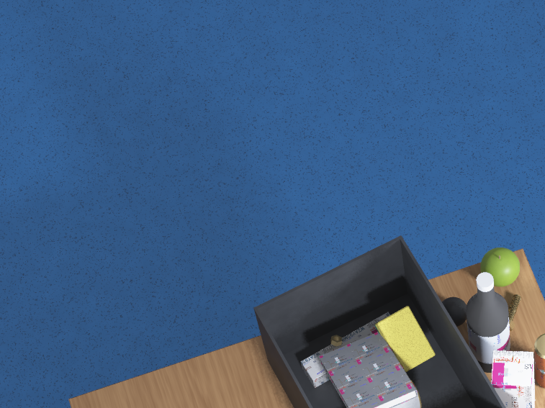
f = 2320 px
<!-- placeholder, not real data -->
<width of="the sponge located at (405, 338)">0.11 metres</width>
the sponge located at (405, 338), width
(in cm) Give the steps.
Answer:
Distance from the camera ~ 419.9 cm
Opposite edges: (390, 347), (421, 330)
Span in pixels = sqrt((421 - 390)**2 + (347 - 330)**2) = 35 px
True span = distance from the camera * span in pixels / focal length = 419.9 * 35 / 2320 = 6.3 cm
